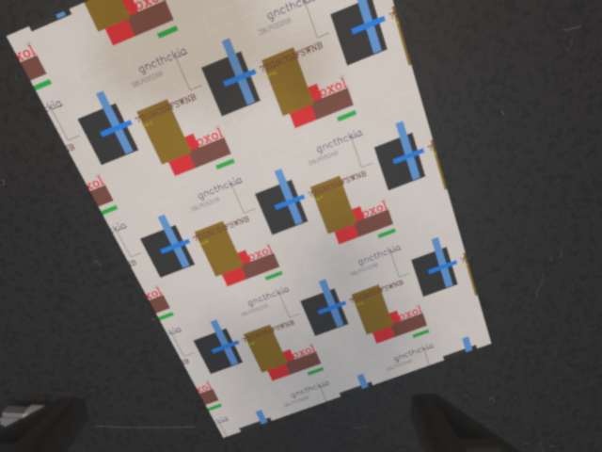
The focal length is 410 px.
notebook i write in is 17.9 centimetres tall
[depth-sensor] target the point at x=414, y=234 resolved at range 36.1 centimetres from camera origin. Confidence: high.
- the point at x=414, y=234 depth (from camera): 36.1 centimetres.
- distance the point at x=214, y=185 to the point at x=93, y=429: 27.6 centimetres.
